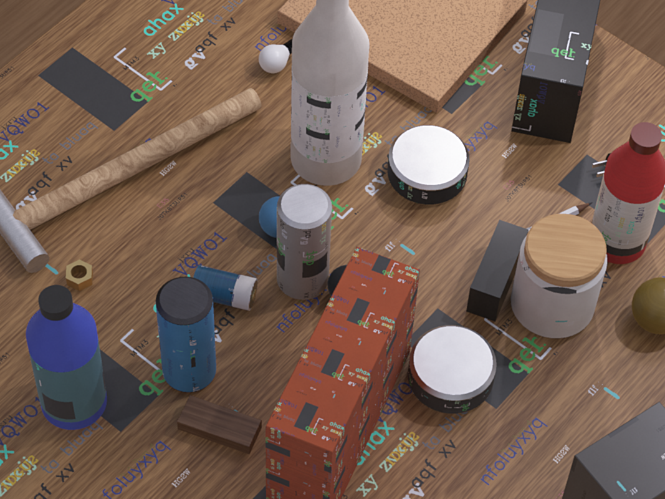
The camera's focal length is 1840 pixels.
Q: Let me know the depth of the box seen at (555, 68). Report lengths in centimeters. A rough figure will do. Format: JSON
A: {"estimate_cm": 192}
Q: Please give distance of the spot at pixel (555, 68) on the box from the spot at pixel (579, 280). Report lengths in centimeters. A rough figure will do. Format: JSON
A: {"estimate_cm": 27}
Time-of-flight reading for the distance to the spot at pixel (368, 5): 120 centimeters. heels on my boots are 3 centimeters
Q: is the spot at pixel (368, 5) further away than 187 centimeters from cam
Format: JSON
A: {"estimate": false}
